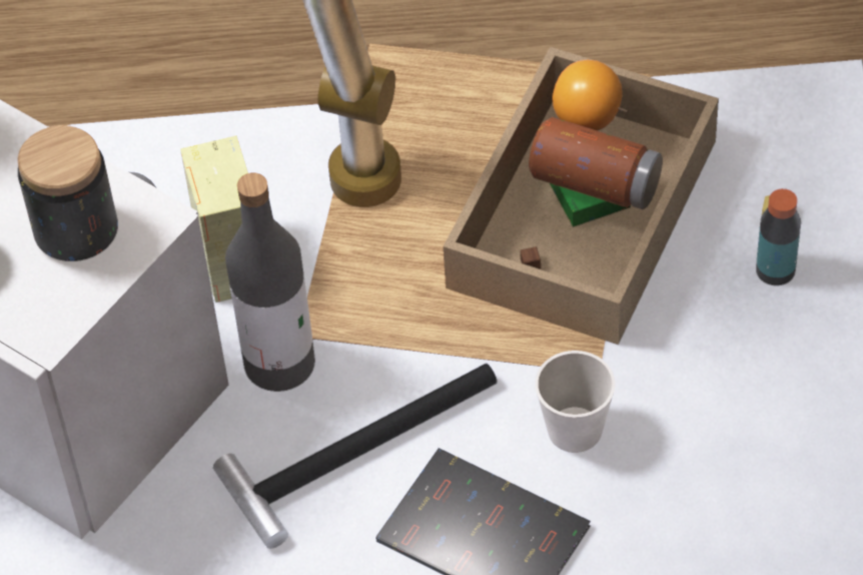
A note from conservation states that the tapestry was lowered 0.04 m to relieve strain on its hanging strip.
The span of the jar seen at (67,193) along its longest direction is 0.13 m.
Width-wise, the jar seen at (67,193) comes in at 0.08 m.
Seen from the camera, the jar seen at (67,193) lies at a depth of 2.51 m.
